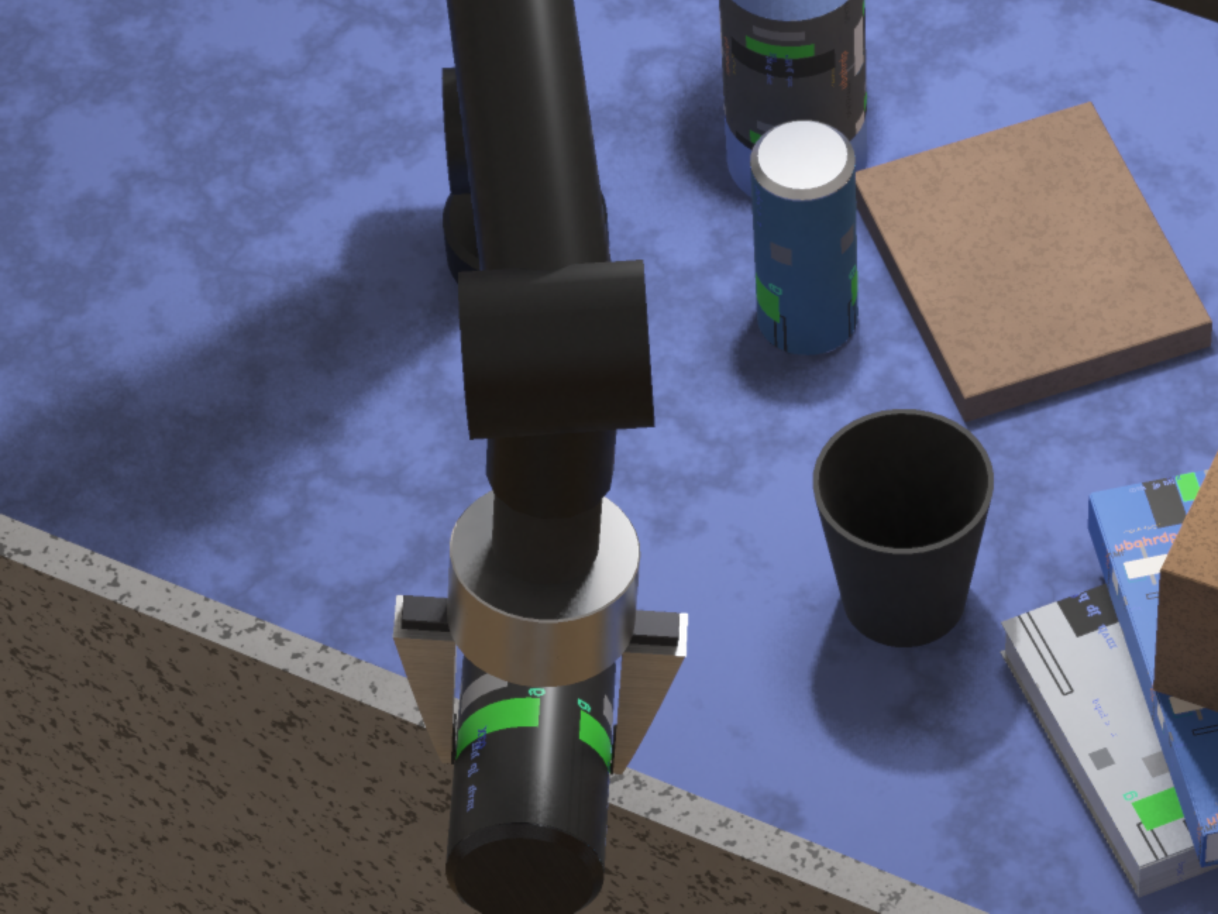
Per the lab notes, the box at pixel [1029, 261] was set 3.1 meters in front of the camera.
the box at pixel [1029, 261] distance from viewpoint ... 3.1 meters
